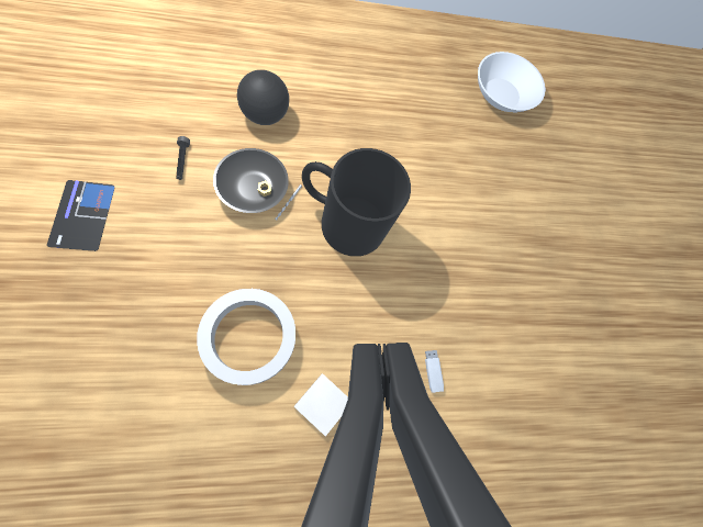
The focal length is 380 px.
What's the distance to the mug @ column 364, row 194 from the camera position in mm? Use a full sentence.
The camera sees the mug @ column 364, row 194 at a depth of 504 mm.
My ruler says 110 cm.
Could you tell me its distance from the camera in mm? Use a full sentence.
Along the camera's viewing axis, the mug @ column 364, row 194 is 1100 mm out.
